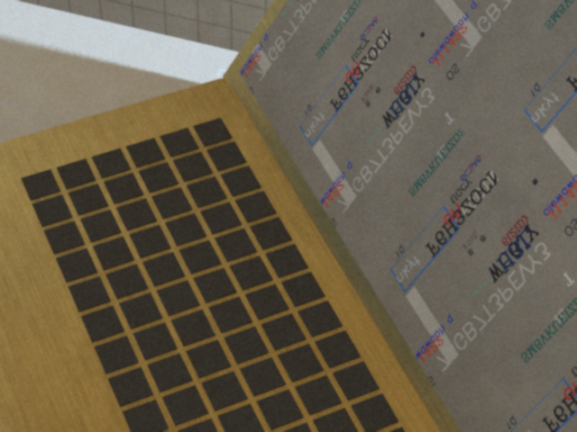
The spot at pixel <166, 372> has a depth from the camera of 59.5 centimetres.
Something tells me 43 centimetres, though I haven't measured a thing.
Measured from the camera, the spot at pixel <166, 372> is 59.5 centimetres away.
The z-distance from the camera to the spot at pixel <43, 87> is 73 centimetres.
